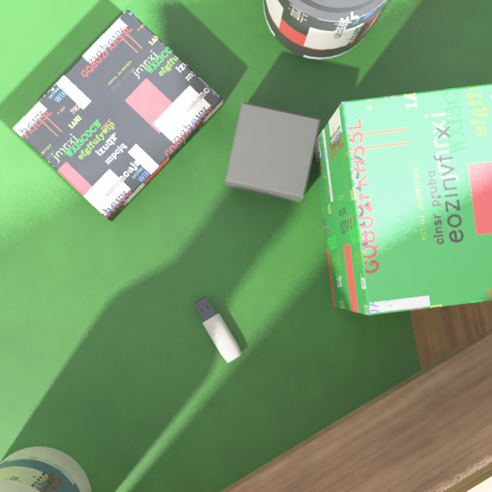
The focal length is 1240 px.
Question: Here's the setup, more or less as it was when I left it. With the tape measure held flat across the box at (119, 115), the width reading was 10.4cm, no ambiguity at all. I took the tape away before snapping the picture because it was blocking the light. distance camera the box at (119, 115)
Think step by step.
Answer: True size = 10.4 cm (as stated)
Endpoints: (62, 175), (176, 55)
Size in the image = √((176 − 62)² + (175 − 55)²) = 166 px
Depth = focal length × true size ÷ size in the image = 1240 × 10.4 ÷ 166 = 77.7 cm
